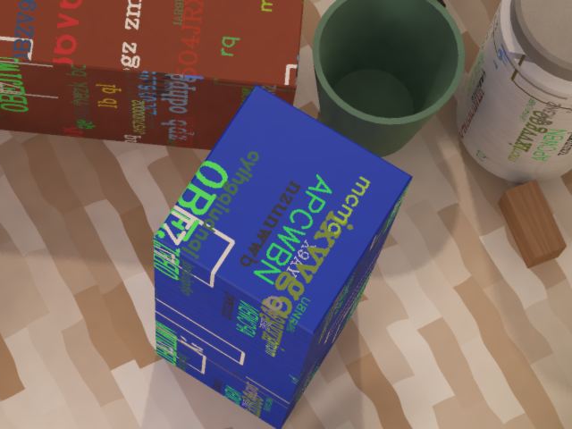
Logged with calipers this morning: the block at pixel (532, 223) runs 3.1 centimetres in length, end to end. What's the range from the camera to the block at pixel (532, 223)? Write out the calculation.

Actual span ≈ 3.1 cm (as stated)
Opposite edges: (515, 187), (548, 260)
Span in the image = √((548 − 515)² + (260 − 187)²) = 80 px
Focal length ≈ 1750 px
Depth = focal length × actual span ÷ span in the image = 1750 × 3.1 ÷ 80 = 67.8 cm
